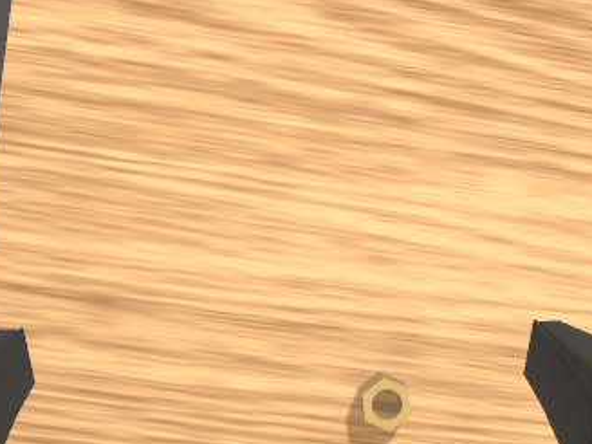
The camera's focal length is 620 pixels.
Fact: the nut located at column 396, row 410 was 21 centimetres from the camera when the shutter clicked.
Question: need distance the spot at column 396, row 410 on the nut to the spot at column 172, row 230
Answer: 10 centimetres.

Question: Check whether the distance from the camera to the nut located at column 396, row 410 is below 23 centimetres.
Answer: Yes.

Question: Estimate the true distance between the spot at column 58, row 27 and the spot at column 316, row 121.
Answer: 9 centimetres.

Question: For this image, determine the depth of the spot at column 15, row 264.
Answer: 21 centimetres.

